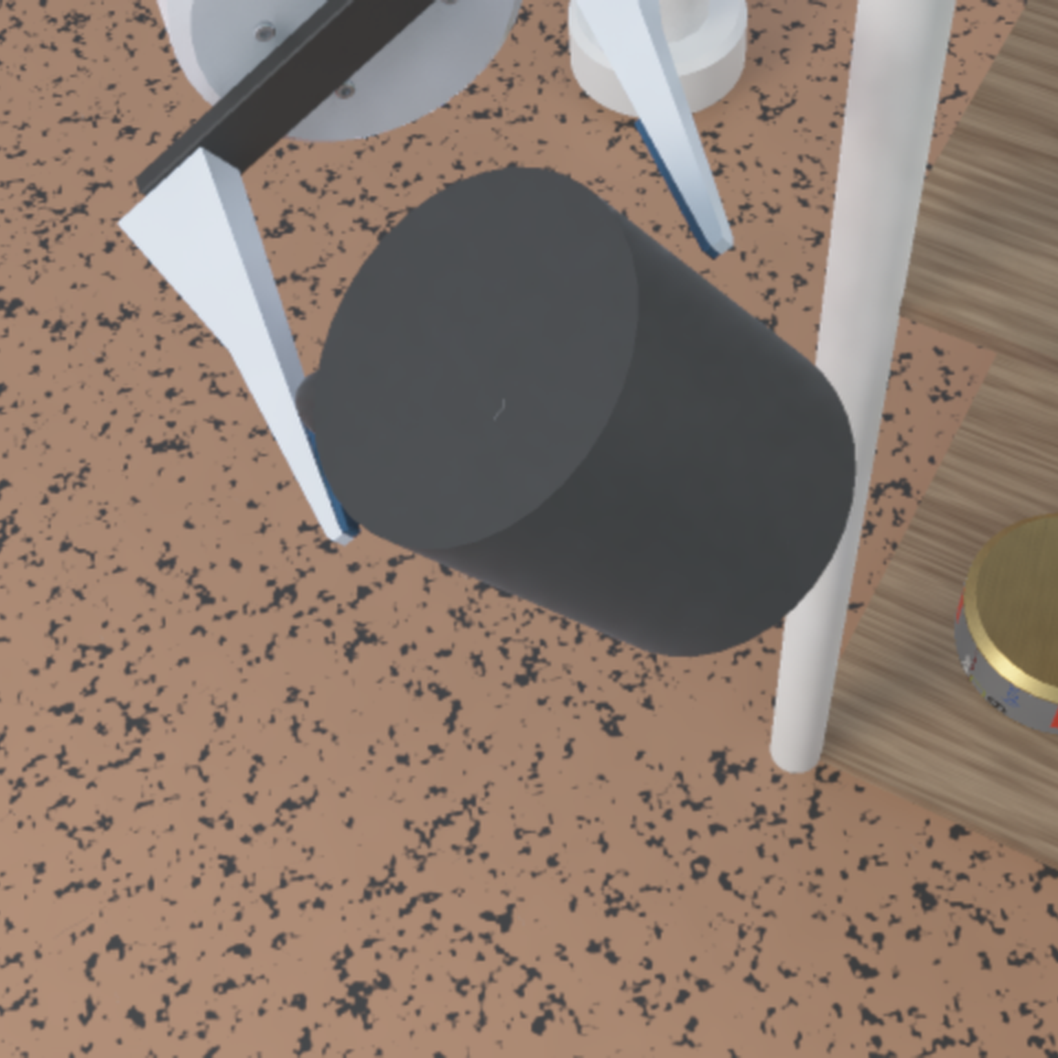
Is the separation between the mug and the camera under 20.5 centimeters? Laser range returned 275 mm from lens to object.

no

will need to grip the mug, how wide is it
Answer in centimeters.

6.3

